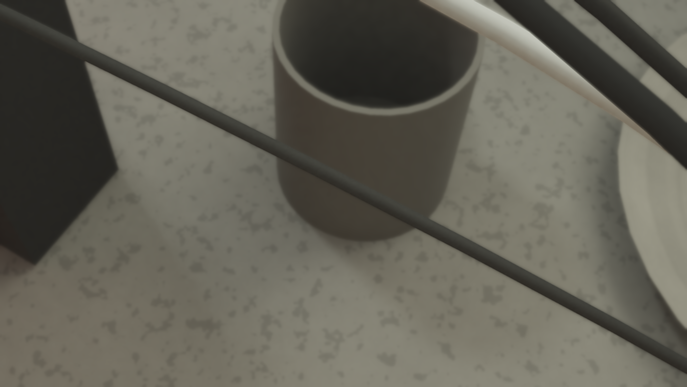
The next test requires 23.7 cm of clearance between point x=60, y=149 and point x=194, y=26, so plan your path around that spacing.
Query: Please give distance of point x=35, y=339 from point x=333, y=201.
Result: Approx. 15 cm
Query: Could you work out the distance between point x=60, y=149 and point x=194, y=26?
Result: Approx. 14 cm
